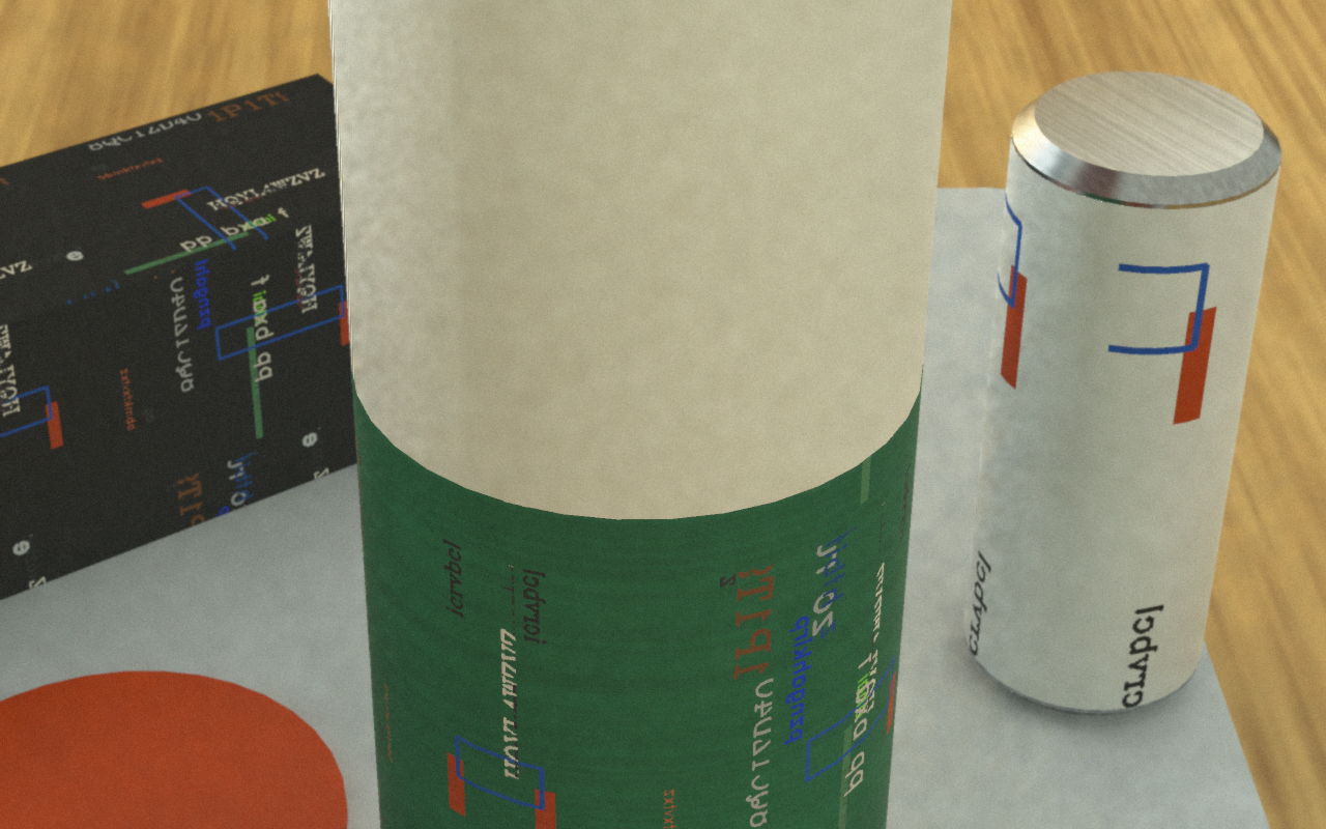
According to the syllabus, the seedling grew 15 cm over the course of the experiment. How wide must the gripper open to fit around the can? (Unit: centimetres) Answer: 5.2 cm
